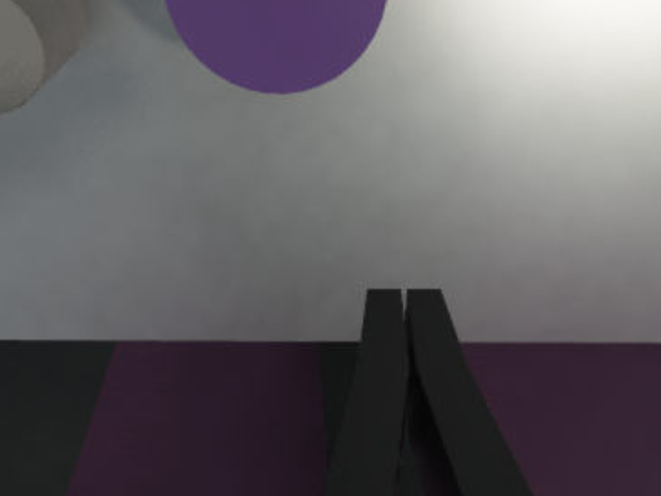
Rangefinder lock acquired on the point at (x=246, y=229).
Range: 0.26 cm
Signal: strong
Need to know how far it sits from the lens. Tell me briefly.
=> About 0.261 m, going by the photo. Is 0.26 cm a typo?
